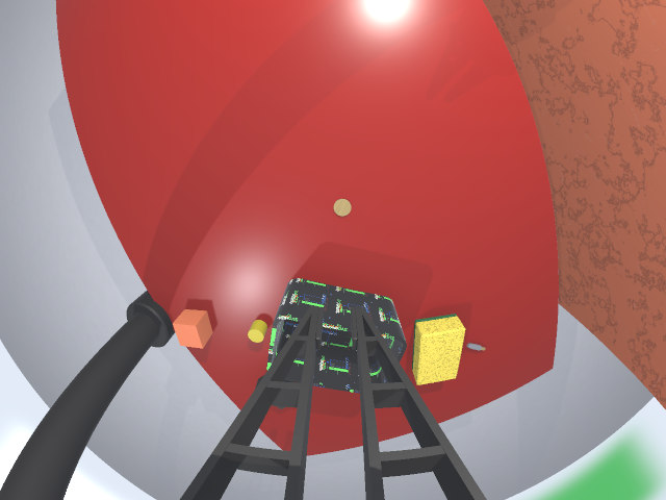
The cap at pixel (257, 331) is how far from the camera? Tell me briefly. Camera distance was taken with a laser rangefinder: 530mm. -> The answer is 530mm.
